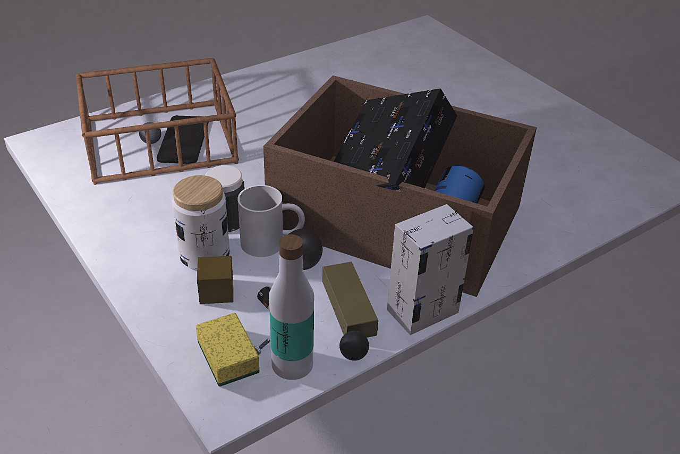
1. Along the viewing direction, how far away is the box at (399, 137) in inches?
Approximately 49.7 in.
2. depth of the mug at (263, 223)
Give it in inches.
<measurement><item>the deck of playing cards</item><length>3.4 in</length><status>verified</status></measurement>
Looks like 50 in.
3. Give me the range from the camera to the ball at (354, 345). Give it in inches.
It's about 44.2 in away.
